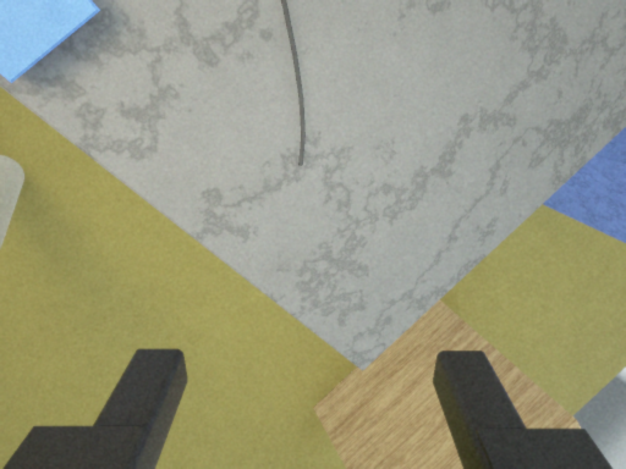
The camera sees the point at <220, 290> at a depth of 132 cm.
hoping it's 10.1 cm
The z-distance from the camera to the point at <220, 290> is 132 cm.
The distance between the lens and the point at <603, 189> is 114.4 cm.
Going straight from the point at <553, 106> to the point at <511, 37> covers 11.4 cm.
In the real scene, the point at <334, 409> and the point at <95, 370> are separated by 97.2 cm, point to point.
